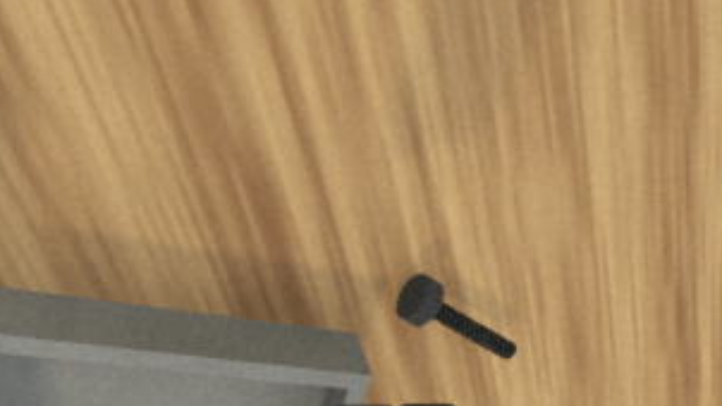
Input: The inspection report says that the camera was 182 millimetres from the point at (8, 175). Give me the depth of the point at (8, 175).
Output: The camera is 182 millimetres from the point at (8, 175).
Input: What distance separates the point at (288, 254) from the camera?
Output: 204 millimetres from the camera.
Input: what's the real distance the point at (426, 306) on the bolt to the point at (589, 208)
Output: I get 53 millimetres.
